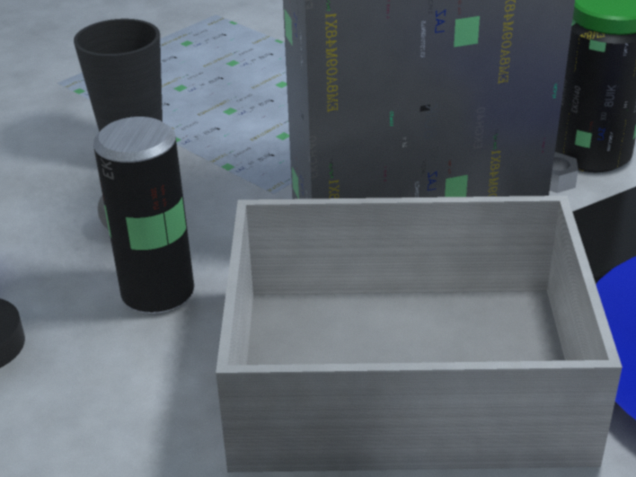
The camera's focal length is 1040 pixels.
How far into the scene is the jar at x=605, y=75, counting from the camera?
817 mm
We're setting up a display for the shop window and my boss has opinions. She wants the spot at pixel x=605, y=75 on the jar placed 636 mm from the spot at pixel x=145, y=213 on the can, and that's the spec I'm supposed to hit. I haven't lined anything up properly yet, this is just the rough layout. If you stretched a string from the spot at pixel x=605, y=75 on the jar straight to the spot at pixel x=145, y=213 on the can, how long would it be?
381 mm
